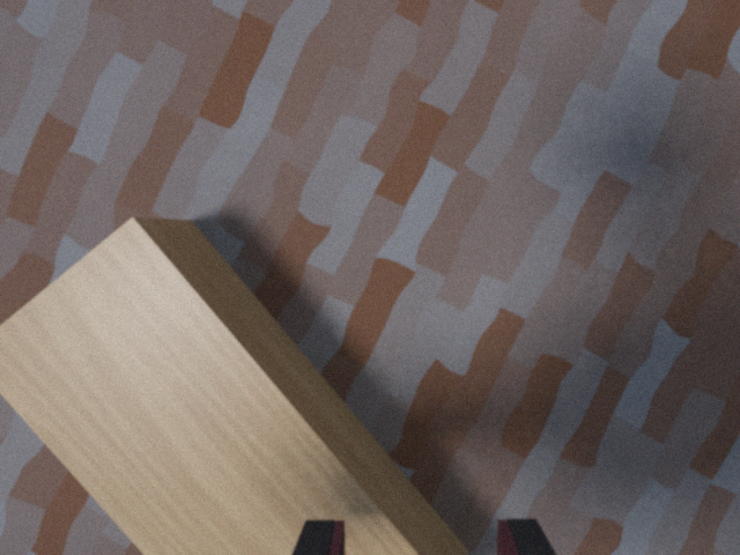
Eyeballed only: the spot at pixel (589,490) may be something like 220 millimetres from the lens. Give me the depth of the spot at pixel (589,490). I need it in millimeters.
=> 191 millimetres
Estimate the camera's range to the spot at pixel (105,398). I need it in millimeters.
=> 146 millimetres
